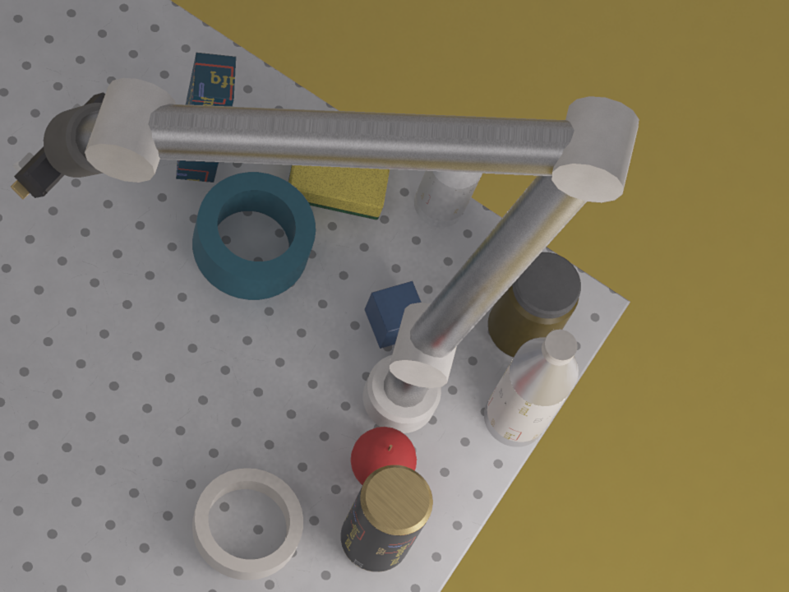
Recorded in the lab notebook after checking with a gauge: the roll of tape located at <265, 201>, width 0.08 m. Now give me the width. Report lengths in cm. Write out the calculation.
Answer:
Real span = 8.0 cm (from the question)
Answer: 8.0 cm
